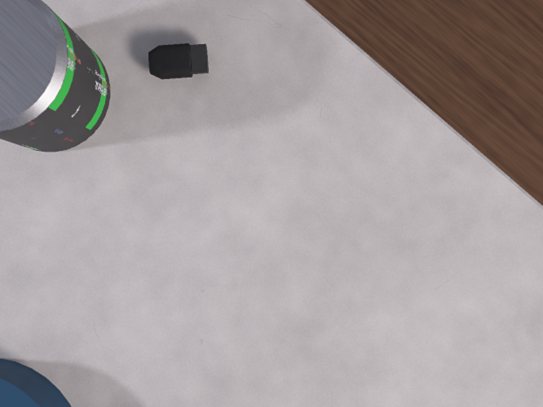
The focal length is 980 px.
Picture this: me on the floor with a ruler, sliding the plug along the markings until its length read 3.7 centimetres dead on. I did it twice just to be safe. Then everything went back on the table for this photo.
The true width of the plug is 2.1 centimetres.
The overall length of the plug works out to 3.7 centimetres.
